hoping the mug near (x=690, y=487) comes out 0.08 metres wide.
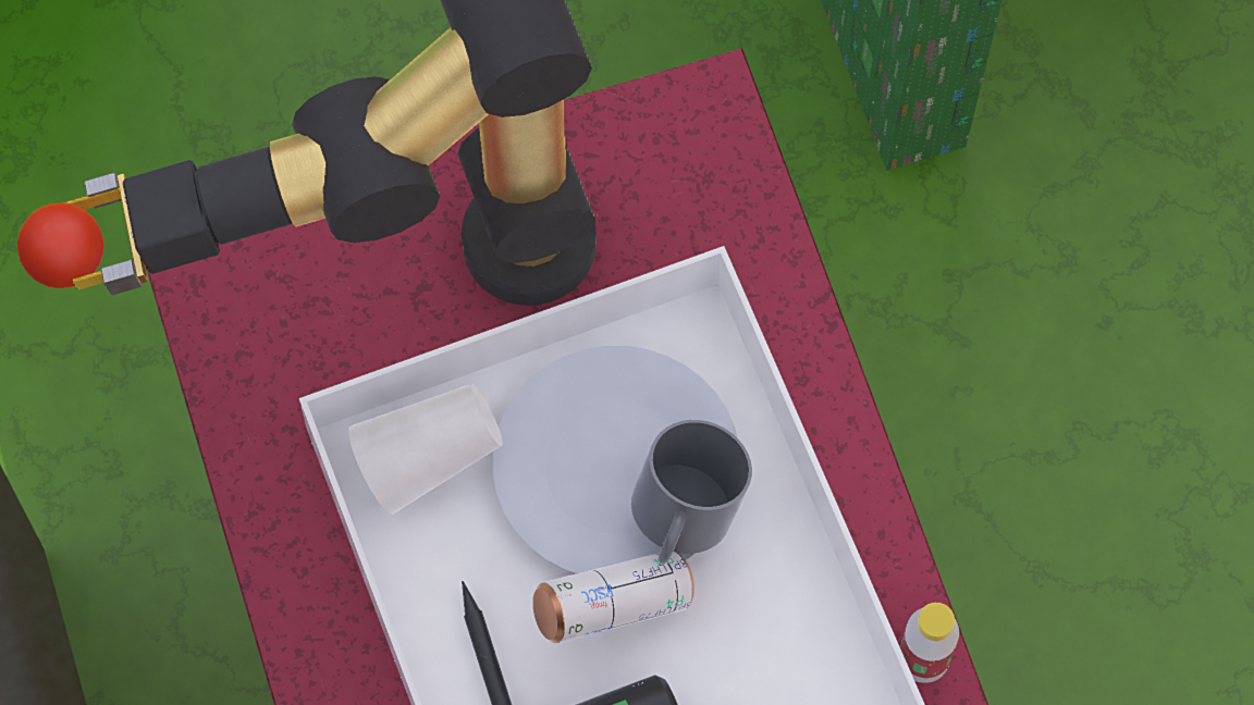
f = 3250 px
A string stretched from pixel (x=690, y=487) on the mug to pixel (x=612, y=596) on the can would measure 0.15 metres.
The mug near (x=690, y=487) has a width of 0.09 metres.
